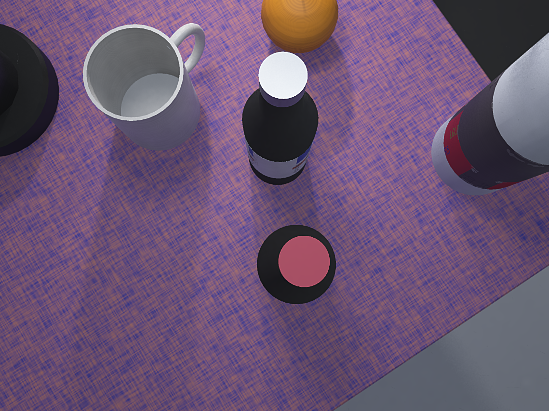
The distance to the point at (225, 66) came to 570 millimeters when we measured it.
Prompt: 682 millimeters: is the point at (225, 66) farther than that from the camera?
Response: No.

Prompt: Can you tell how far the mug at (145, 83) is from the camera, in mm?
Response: 563 millimeters.

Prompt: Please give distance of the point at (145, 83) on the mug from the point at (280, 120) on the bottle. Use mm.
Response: 246 millimeters.

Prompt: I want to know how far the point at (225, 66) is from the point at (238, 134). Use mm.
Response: 76 millimeters.

